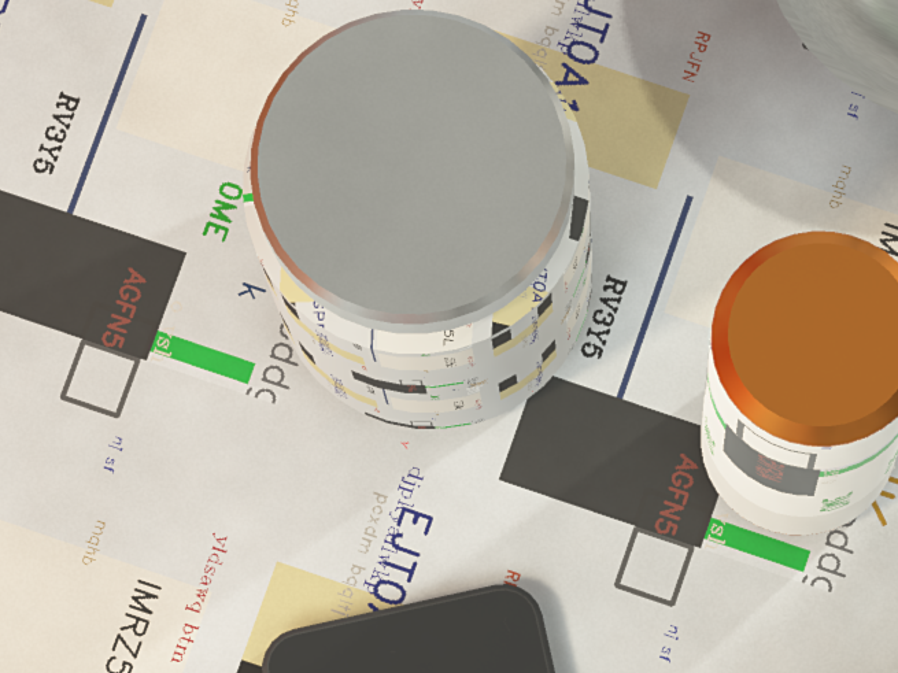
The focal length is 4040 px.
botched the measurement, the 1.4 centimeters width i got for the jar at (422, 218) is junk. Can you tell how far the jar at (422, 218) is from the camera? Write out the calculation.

Physical size ≈ 8.5 cm
Opposite edges: (263, 272), (587, 164)
Size in the image = sqrt((587 - 263)^2 + (272 - 164)^2) = 342 px
Depth = focal length * physical size / size in the image = 4040 * 8.5 / 342 = 100.4 cm
